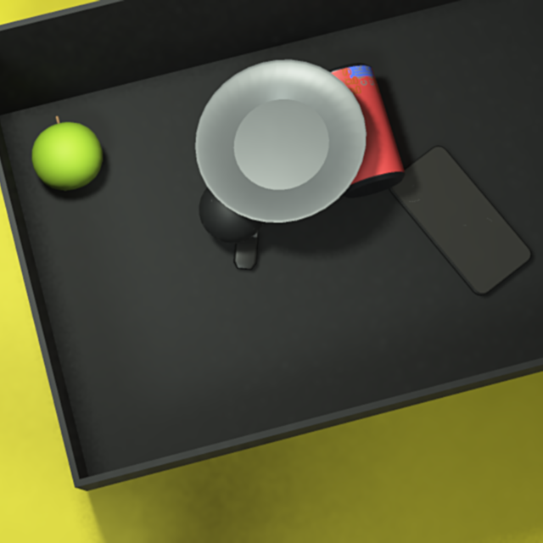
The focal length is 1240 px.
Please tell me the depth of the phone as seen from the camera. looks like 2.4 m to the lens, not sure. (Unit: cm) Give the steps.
Physical span ≈ 15.0 cm
Edges: (412, 163), (507, 278)
Apparent span = √((507 − 412)² + (278 − 163)²) = 149 px
Depth = focal length × physical span ÷ apparent span = 1240 × 15.0 ÷ 149 = 124.8 cm
